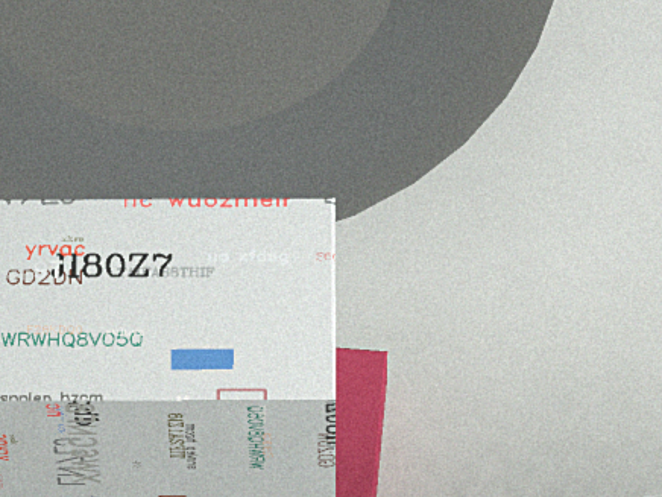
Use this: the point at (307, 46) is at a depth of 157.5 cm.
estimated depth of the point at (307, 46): 157.5 cm.
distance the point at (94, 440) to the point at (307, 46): 40.1 cm.
